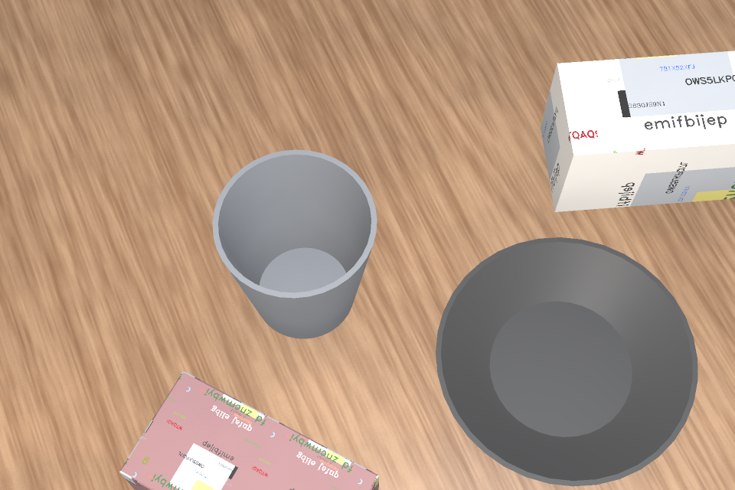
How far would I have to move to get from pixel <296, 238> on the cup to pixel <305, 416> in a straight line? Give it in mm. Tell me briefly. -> Just about 108 millimetres.
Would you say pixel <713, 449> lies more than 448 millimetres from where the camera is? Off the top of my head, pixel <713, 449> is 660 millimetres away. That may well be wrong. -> Yep
